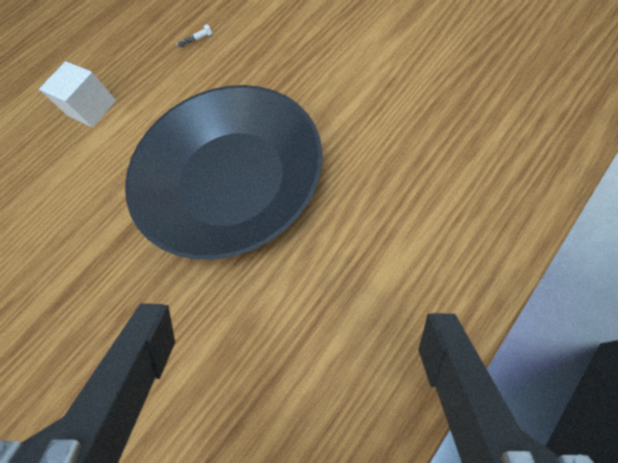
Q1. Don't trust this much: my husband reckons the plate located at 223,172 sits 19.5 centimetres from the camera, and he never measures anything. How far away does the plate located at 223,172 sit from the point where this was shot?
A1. 28.6 centimetres.

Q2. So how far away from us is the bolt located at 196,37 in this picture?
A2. 34.9 centimetres.

